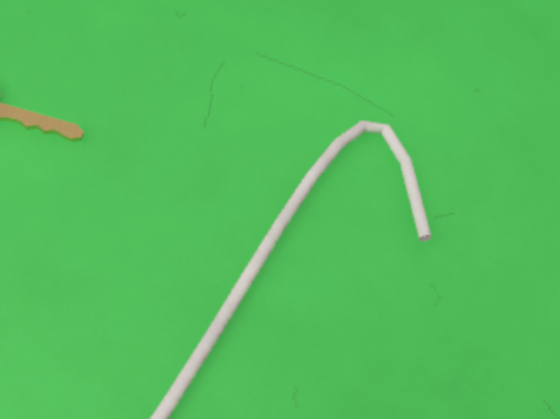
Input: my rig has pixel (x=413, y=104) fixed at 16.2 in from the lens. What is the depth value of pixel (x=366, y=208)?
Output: 14.6 in
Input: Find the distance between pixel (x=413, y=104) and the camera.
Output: 16.2 in
